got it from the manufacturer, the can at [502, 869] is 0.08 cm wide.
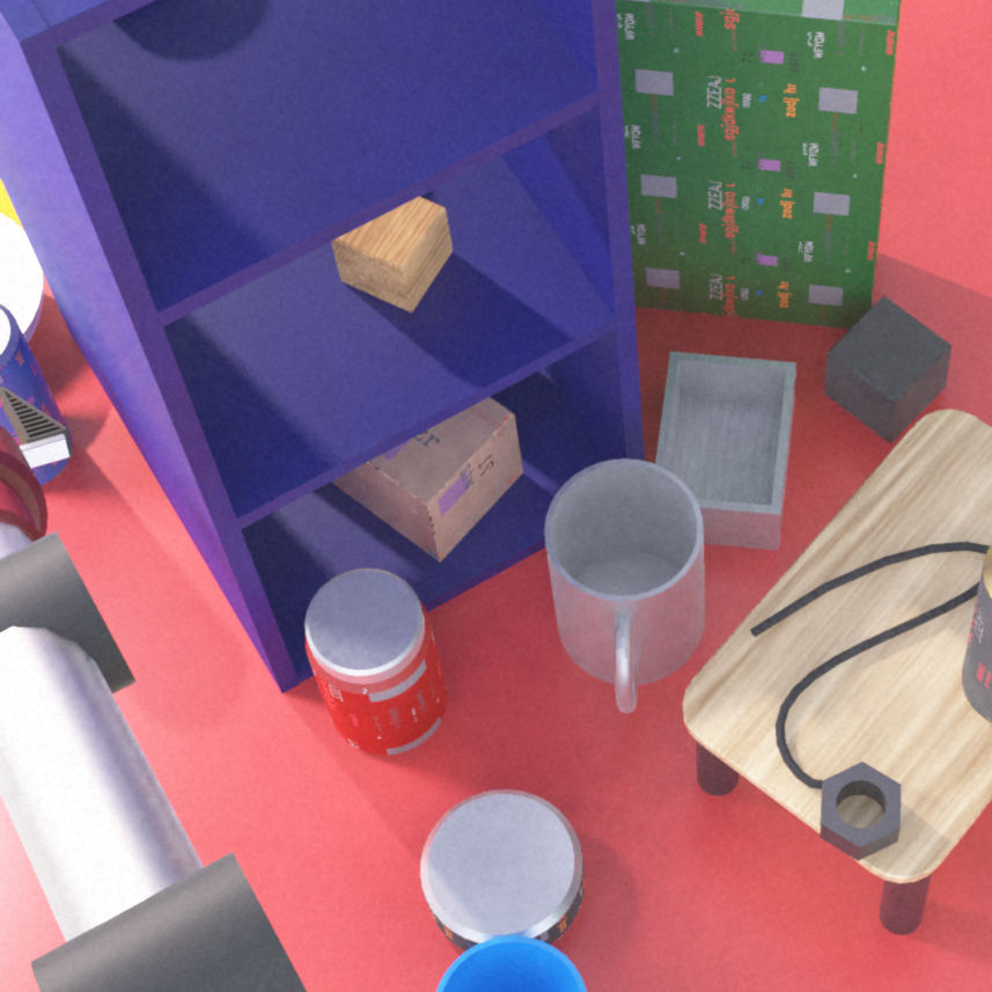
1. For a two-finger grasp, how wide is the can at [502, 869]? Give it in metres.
Roughly 0.08 metres. The 0.08 cm figure must have the wrong number or unit.
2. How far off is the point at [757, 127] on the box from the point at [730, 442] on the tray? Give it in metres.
0.21 metres
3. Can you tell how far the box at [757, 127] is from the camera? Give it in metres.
1.35 metres
